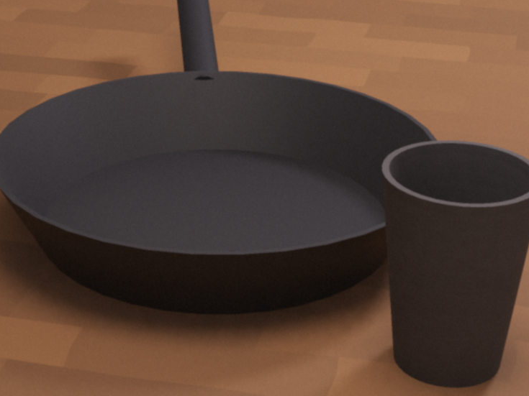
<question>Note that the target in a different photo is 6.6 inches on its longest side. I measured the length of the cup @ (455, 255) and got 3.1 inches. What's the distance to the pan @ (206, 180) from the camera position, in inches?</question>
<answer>22</answer>
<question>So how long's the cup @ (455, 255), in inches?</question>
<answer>3.1</answer>
